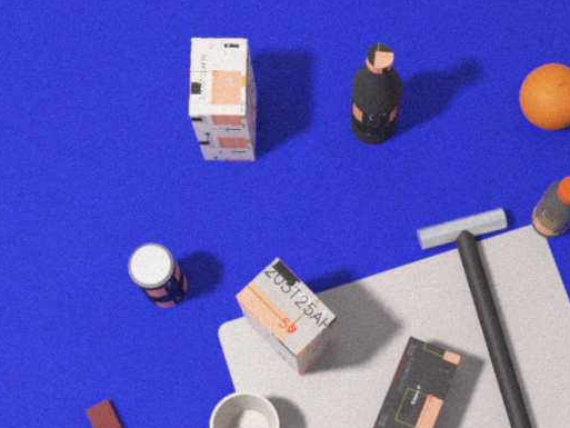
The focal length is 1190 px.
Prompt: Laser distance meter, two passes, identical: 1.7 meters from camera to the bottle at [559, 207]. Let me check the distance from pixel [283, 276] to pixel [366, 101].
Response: 0.29 meters

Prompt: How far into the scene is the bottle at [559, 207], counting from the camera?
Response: 1.7 meters

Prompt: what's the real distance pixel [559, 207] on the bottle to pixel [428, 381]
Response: 0.31 meters

